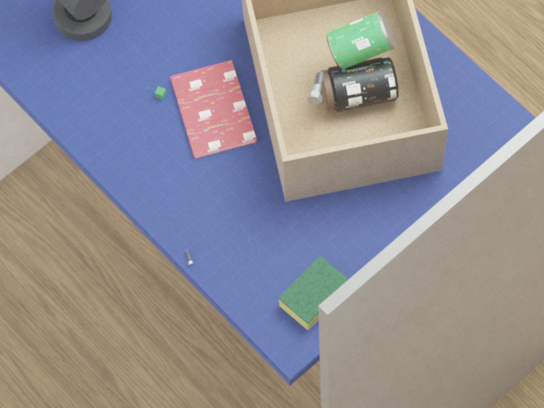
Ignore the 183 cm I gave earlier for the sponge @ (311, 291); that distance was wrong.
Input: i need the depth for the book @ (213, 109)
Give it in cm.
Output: 352
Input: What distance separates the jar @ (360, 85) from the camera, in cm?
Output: 345
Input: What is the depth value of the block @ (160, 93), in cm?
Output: 353
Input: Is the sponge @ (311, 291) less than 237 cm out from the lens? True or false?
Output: false
